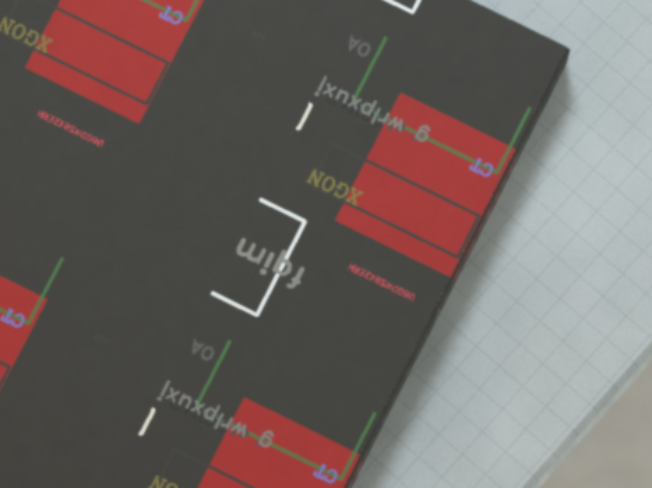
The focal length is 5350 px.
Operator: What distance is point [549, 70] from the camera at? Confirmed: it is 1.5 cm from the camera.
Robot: 1.5 cm can't be right. It looks like about 1.47 m.
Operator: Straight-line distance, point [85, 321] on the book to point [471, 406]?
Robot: 0.11 m.
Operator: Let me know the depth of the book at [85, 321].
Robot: 1.45 m.
